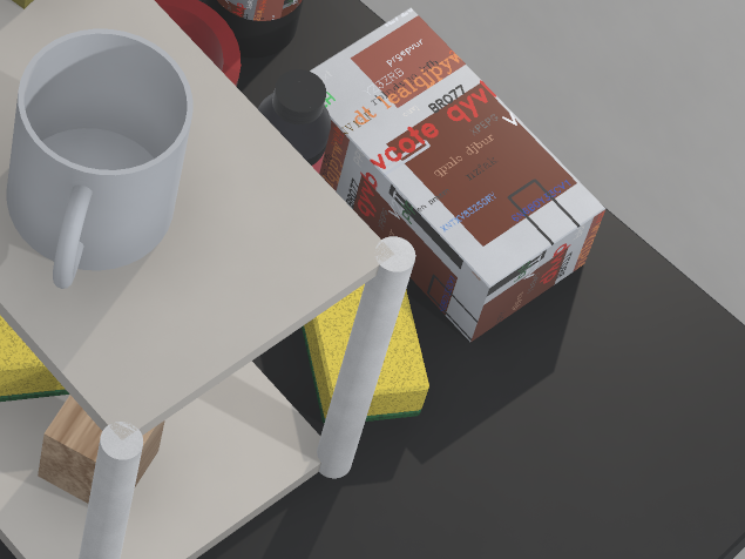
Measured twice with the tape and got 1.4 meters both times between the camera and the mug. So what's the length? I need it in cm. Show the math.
Distance ≈ 140.0 cm (as stated)
Endpoints: (85, 269), (113, 29)
Apparent span = √((113 - 85)² + (269 - 29)²) = 242 px
Focal length ≈ 3480 px
Real span = distance × apparent span / focal length = 140.0 × 242 / 3480 = 9.7 cm
